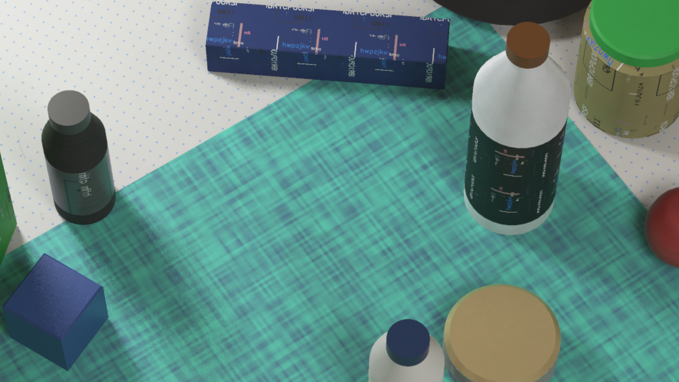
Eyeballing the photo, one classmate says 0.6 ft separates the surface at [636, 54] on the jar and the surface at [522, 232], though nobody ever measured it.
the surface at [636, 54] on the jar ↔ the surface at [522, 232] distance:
0.5 ft
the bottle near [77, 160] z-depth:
5.8 ft
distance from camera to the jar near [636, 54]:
5.9 ft
